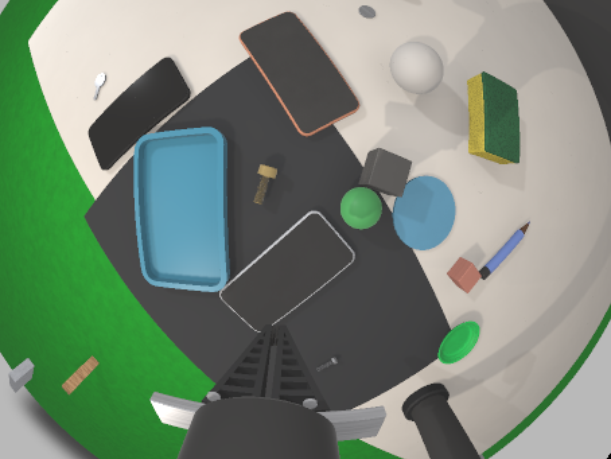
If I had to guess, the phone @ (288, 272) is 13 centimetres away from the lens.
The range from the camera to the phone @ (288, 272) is 27 centimetres.
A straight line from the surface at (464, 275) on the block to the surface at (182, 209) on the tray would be 35 centimetres long.
